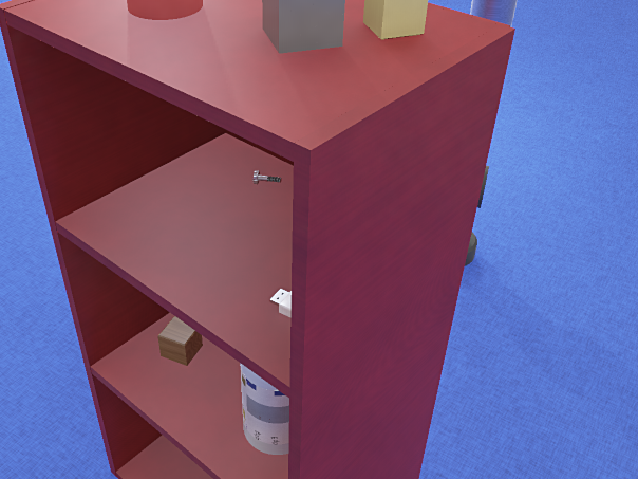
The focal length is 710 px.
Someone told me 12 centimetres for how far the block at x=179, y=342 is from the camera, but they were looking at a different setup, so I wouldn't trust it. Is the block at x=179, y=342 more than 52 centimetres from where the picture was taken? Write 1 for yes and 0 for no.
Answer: 1
